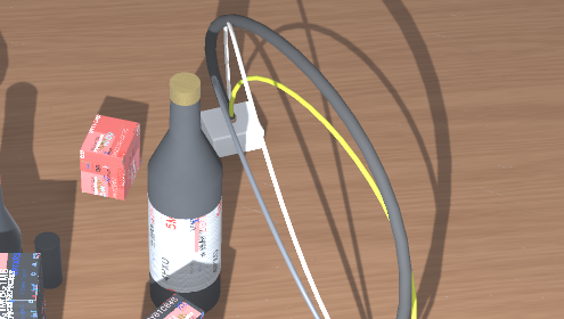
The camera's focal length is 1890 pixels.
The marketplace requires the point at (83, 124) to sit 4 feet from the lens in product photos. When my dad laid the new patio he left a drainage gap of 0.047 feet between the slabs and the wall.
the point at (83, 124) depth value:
7.3 feet.
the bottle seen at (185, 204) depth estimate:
6.2 feet.
